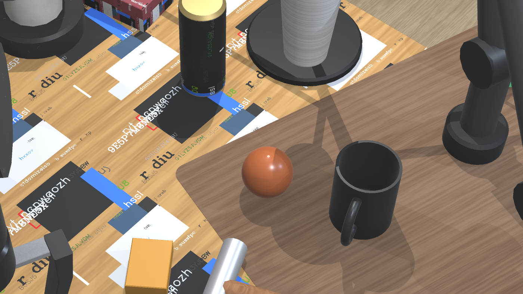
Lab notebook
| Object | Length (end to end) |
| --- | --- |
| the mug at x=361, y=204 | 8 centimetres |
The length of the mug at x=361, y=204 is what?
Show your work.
Actual span ≈ 8.0 cm, as given
So the length is 8.0 cm.
